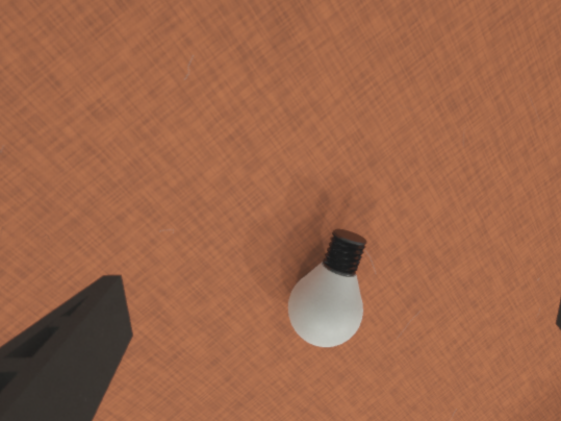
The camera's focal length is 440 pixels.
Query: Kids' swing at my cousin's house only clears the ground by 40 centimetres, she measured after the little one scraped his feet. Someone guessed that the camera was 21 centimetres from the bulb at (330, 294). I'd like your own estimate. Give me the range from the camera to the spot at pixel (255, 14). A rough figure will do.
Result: 18 centimetres
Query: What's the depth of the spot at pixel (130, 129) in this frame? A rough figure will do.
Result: 18 centimetres
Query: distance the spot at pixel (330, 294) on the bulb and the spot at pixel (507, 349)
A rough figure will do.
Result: 17 centimetres
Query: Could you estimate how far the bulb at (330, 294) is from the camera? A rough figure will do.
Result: 20 centimetres
